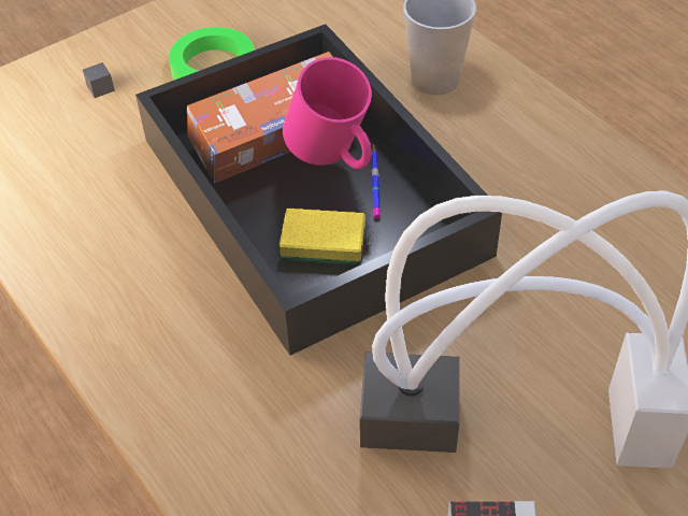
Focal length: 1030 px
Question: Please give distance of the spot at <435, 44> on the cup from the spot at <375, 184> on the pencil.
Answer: The segment joining the spot at <435, 44> on the cup and the spot at <375, 184> on the pencil has a length of 193 millimetres.

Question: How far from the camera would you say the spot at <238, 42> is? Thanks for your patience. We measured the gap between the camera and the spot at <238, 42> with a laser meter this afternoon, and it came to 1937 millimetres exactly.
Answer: Along the camera's viewing axis, the spot at <238, 42> is 1937 millimetres out.

